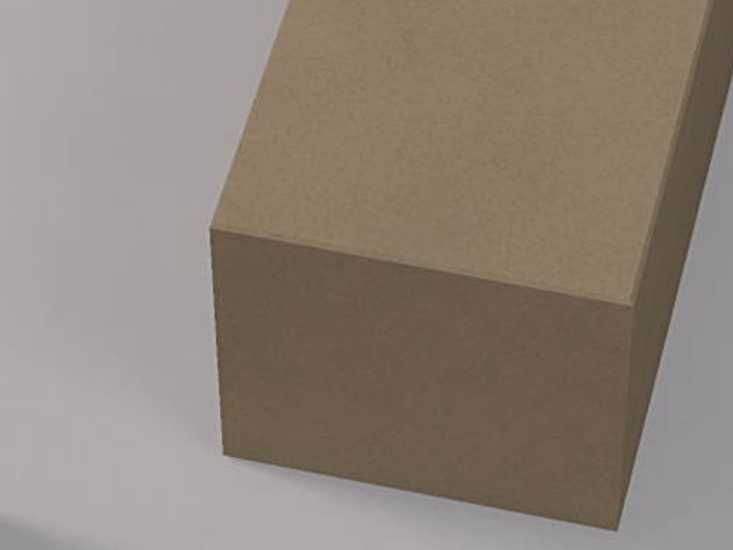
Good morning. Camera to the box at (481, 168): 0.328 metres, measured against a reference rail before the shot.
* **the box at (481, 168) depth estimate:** 0.328 metres.
